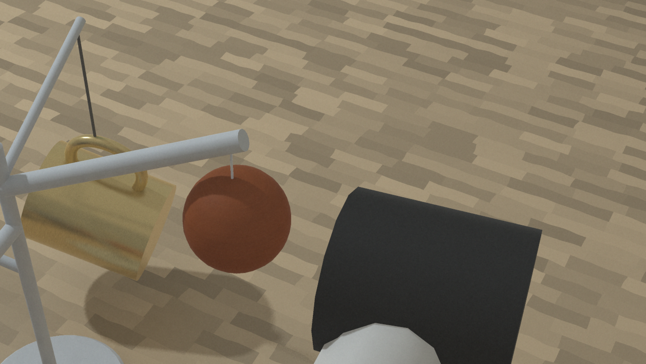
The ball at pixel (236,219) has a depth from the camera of 559 millimetres.
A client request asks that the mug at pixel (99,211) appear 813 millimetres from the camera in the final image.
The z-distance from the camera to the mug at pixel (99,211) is 760 millimetres.
